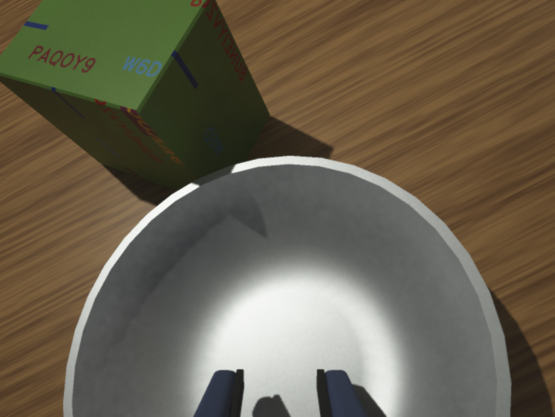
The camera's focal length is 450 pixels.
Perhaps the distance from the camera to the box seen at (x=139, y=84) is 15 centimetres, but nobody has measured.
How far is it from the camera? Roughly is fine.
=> 13 centimetres
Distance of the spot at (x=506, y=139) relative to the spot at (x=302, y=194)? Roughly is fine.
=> 8 centimetres
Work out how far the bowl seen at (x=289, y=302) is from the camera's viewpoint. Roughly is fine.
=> 16 centimetres
